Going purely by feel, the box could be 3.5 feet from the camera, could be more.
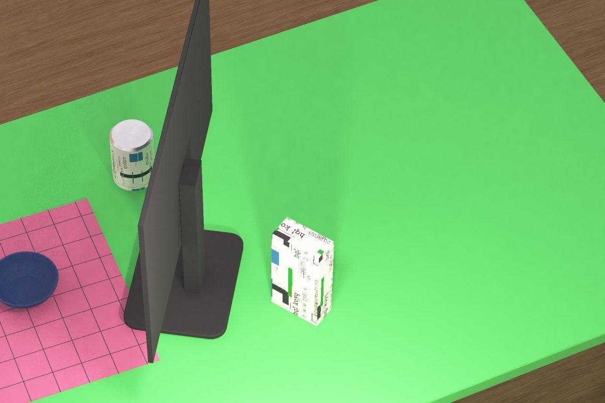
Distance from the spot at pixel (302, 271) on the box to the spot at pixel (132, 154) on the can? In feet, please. 1.3
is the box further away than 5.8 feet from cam yes
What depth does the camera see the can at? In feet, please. 11.1
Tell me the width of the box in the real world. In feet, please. 0.3
